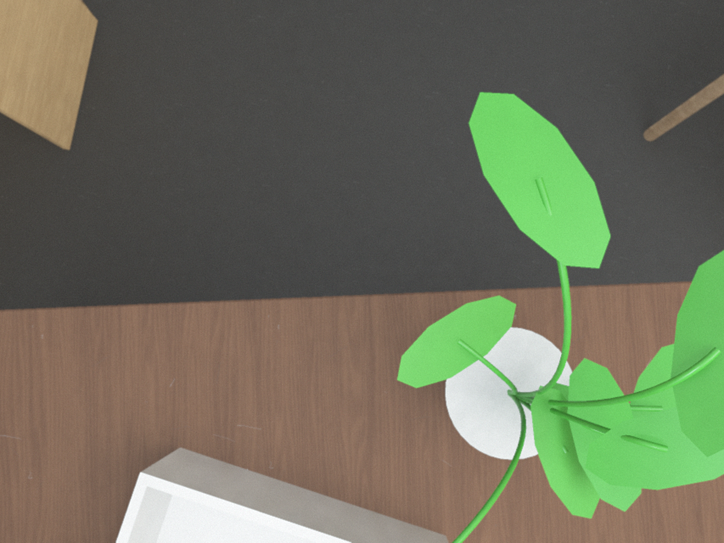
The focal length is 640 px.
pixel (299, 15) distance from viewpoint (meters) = 1.48
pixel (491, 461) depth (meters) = 0.69
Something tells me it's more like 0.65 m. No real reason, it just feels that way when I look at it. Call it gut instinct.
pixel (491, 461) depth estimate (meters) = 0.69
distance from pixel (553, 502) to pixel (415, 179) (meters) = 0.89
